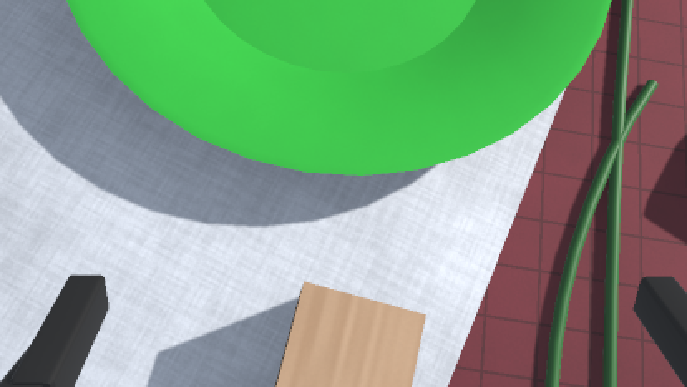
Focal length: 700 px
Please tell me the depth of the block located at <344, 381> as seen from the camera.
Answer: In camera coordinates, the block located at <344, 381> has a depth of 17.3 cm.
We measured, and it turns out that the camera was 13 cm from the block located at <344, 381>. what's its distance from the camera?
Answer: The distance between the lens and the block located at <344, 381> is 13 cm.
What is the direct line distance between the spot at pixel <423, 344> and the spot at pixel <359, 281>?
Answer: The direct distance between the spot at pixel <423, 344> and the spot at pixel <359, 281> works out to 1.9 cm.
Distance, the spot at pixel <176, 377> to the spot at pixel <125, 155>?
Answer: From the spot at pixel <176, 377> to the spot at pixel <125, 155> it is 5.1 cm.
